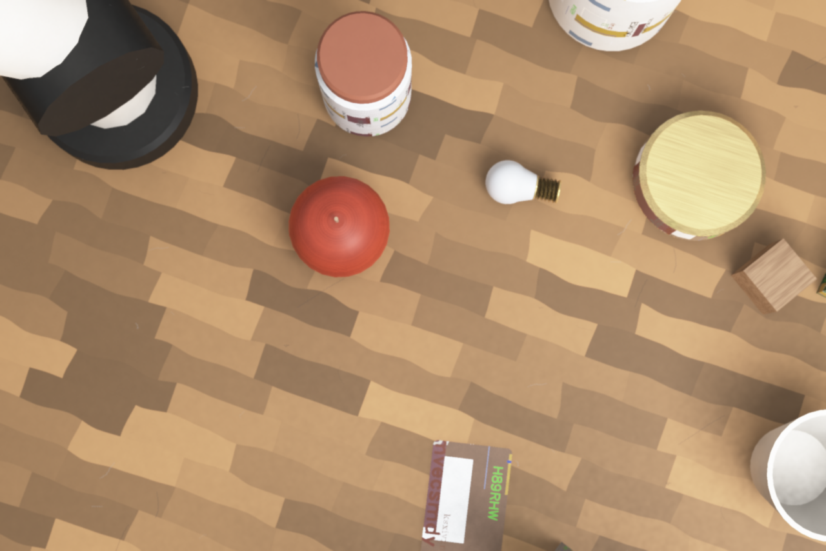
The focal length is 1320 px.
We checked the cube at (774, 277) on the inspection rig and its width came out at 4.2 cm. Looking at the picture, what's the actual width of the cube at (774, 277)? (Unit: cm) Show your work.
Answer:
Physical span ≈ 4.2 cm (given)
There's nothing to calculate: the width is 4.2 cm.
